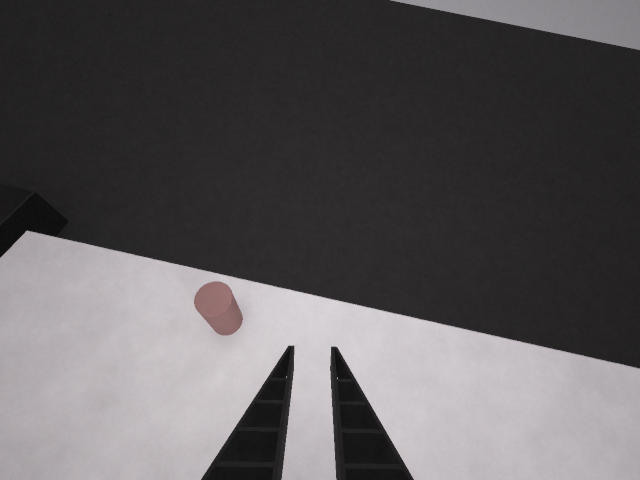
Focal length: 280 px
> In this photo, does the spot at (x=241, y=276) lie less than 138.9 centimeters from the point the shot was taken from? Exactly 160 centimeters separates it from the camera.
no
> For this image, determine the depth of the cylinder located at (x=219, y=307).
36.2 centimeters
